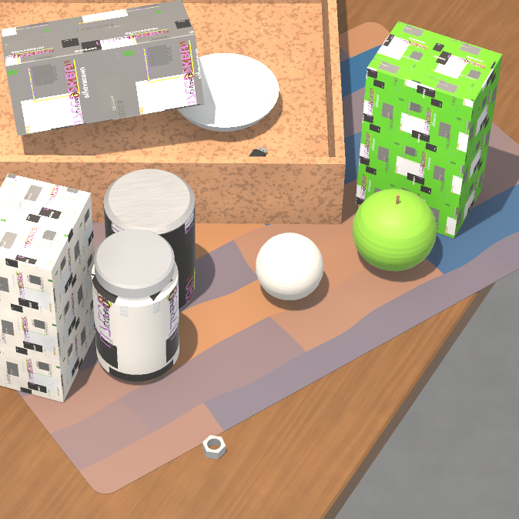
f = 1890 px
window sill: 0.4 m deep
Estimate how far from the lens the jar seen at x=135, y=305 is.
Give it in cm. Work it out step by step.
Real size ≈ 6.7 cm
Edges: (93, 305), (178, 304)
Size in pixels = √((178 - 93)² + (305 - 304)²) = 85 px
Depth = focal length × real size / size in pixels = 1890 × 6.7 / 85 = 149.0 cm
